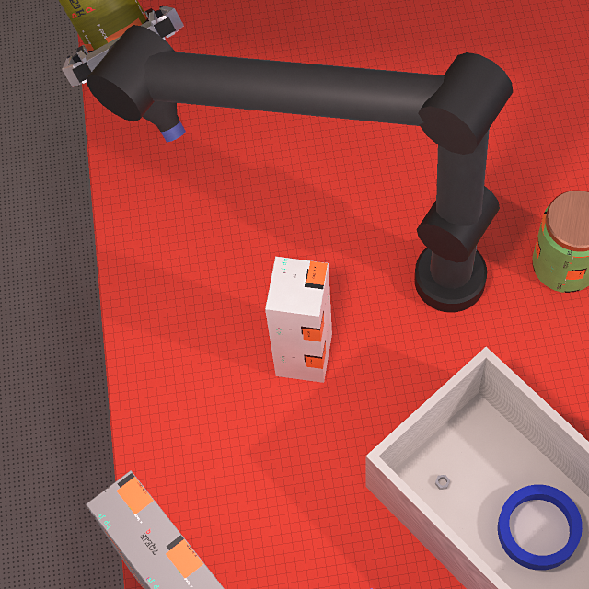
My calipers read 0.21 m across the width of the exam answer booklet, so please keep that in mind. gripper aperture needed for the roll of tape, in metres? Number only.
0.1
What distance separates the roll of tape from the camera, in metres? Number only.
1.61
